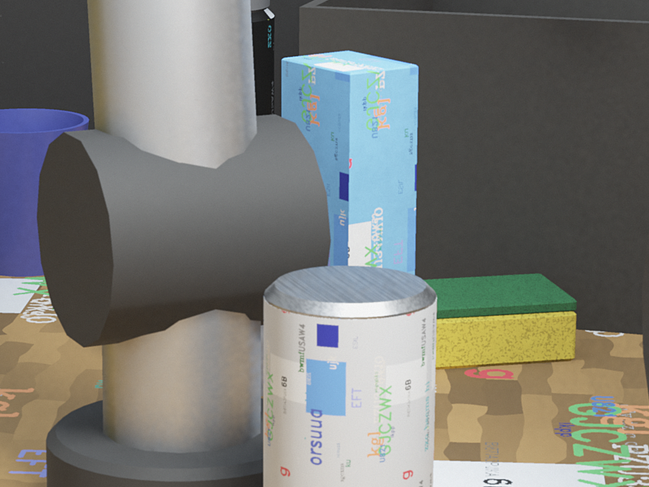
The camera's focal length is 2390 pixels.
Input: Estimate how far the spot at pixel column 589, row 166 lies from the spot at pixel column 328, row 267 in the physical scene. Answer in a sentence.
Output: That's roughly 37.8 centimeters.
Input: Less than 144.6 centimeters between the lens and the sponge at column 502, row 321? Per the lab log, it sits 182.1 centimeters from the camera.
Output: no
